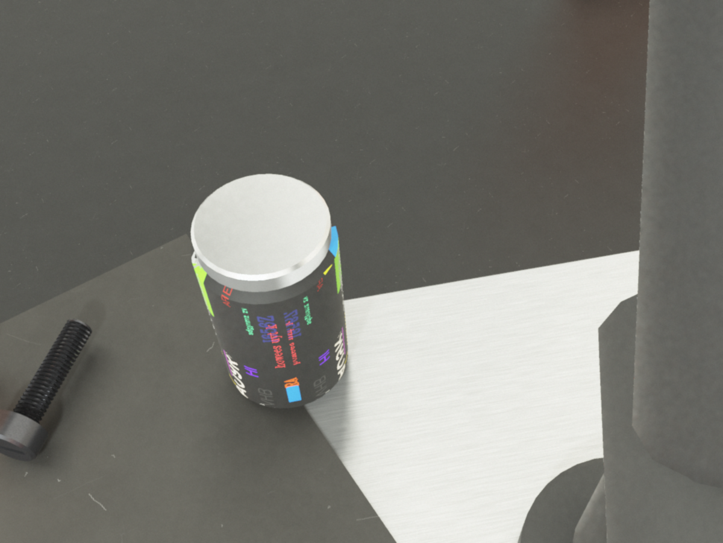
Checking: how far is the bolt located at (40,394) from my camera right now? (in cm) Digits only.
53.8
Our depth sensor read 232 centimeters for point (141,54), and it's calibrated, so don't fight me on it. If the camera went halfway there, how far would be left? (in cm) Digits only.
116
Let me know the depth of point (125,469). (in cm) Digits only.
53.2
